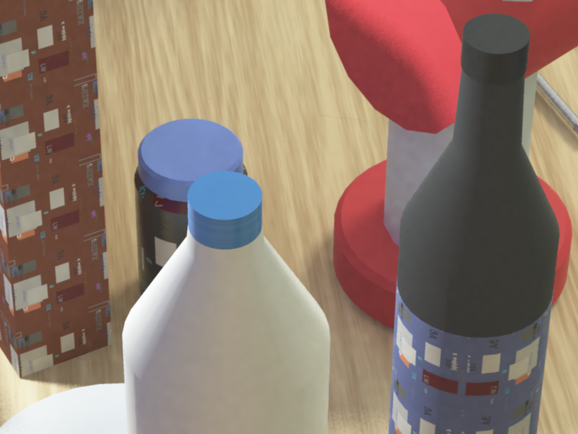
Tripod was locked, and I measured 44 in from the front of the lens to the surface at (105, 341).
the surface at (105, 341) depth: 44 in
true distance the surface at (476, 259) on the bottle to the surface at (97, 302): 9.6 in
